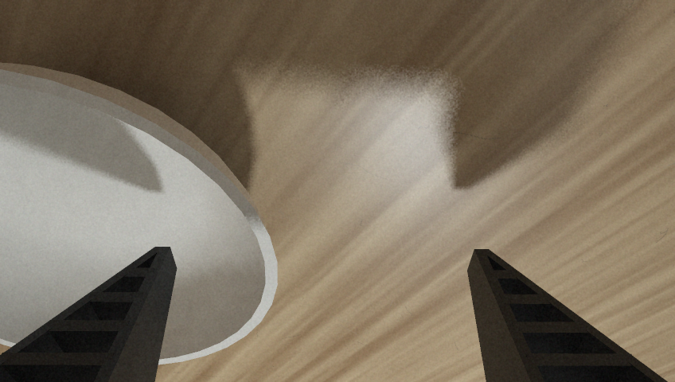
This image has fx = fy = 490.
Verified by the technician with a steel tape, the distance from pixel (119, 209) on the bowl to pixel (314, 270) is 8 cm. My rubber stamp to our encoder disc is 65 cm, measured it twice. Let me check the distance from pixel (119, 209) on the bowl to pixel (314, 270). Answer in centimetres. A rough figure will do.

8 cm

